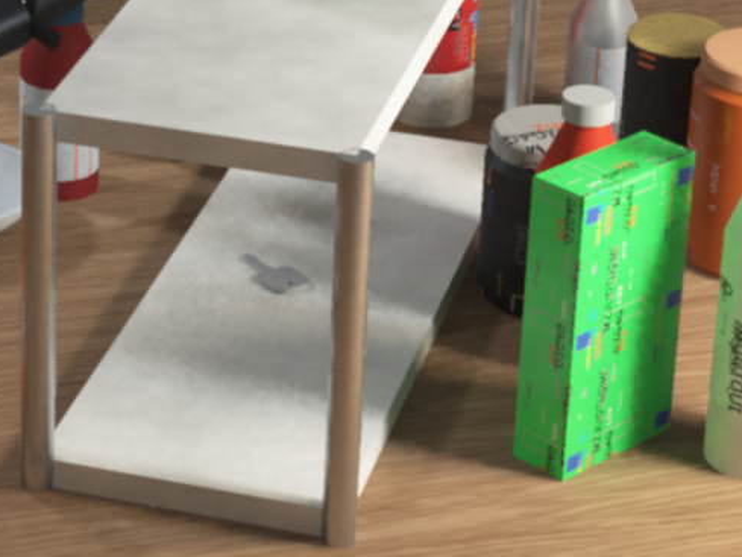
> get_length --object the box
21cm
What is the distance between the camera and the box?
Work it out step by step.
Real size = 21.0 cm (given)
Edge pixels: (586, 467), (616, 144)
Size in the image = √((616 - 586)² + (467 - 144)²) = 324 px
Focal length ≈ 3230 px
Distance = focal length × real size / size in the image = 3230 × 21.0 / 324 = 209.4 cm
